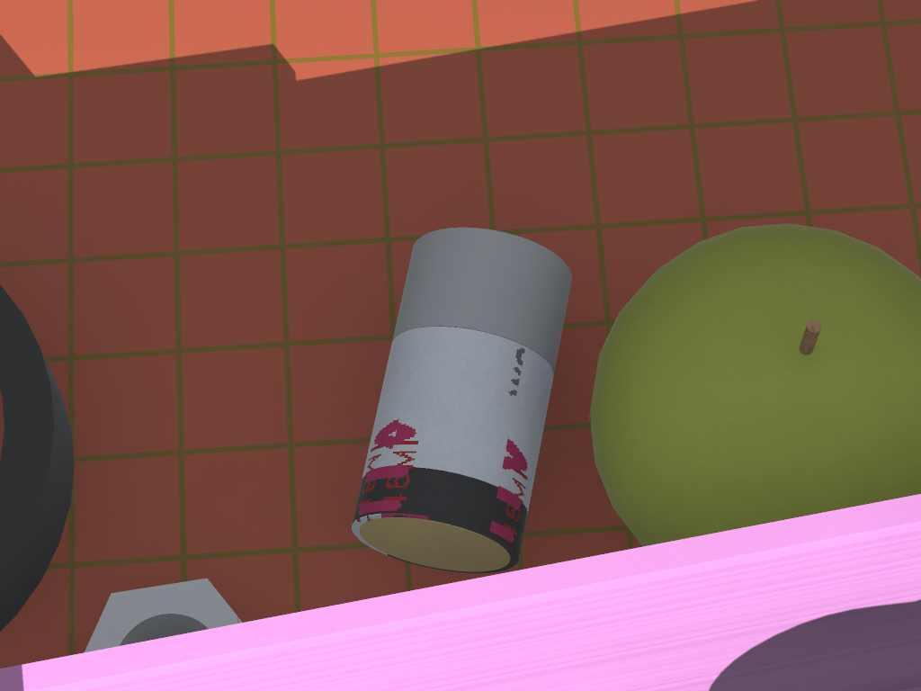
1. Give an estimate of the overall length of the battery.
around 6.8 cm
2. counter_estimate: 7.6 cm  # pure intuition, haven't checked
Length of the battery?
around 6.8 cm
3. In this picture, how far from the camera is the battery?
around 42.9 cm
